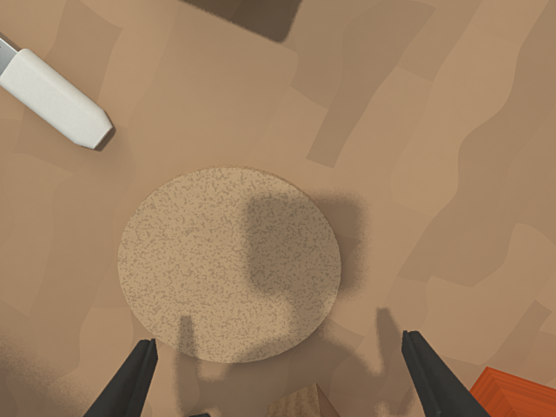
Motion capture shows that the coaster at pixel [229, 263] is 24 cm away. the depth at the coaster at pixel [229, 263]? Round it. 24 cm, going by the figure you gave.
